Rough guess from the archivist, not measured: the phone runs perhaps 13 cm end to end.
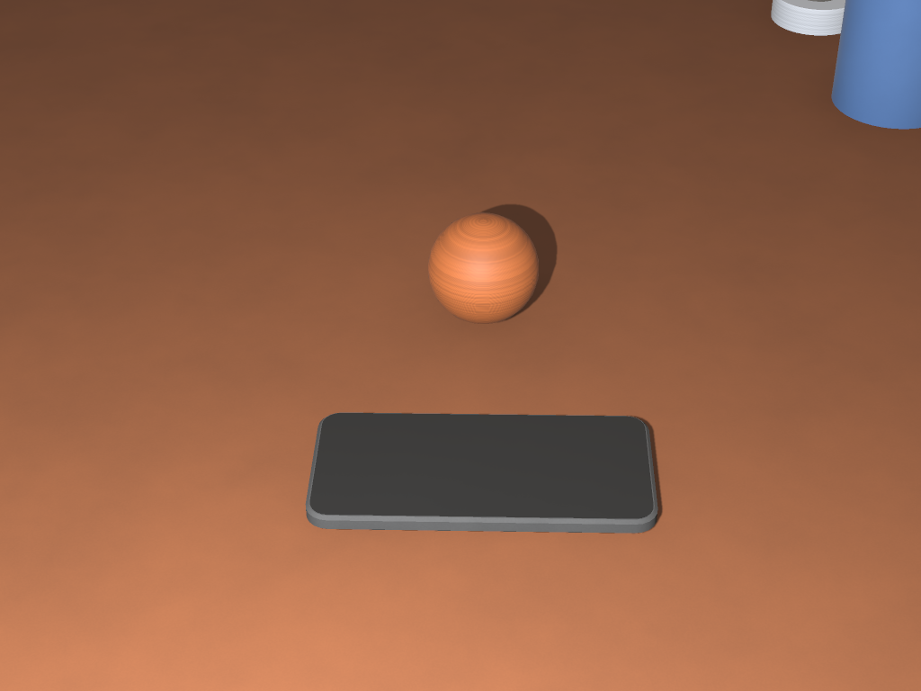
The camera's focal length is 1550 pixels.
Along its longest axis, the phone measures 15 cm.
